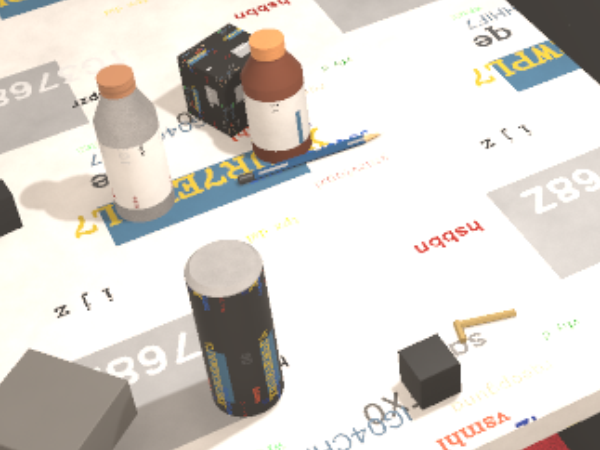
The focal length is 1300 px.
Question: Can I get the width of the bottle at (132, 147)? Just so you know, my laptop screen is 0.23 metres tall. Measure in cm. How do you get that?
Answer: Distance ≈ 105.8 cm
Edge pixels: (101, 150), (161, 135)
Apparent span = √((161 - 101)² + (150 - 135)²) = 62 px
Actual span = distance × apparent span / focal length = 105.8 × 62 / 1300 = 5.0 cm
